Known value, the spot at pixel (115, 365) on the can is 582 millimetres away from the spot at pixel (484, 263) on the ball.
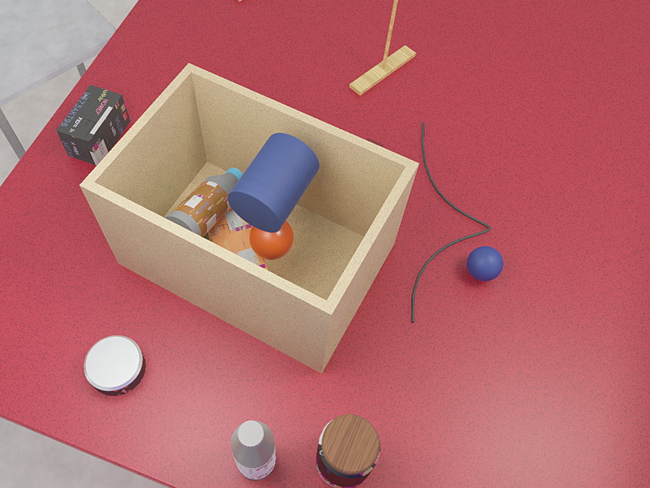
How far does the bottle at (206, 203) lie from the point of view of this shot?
894 millimetres
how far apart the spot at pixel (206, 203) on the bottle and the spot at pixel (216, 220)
33 millimetres
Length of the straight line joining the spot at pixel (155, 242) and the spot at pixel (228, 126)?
251 millimetres
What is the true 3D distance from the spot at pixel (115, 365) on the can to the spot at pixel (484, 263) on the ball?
582 millimetres
